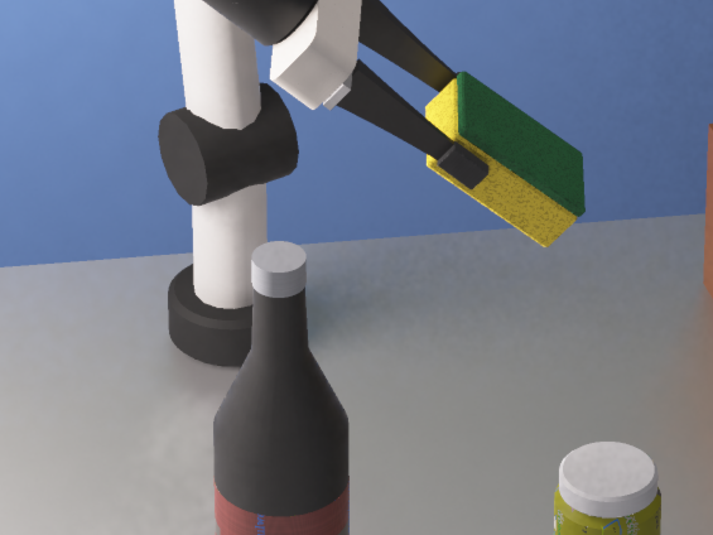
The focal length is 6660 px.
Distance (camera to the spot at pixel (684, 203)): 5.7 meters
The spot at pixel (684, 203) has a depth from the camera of 5.7 meters.
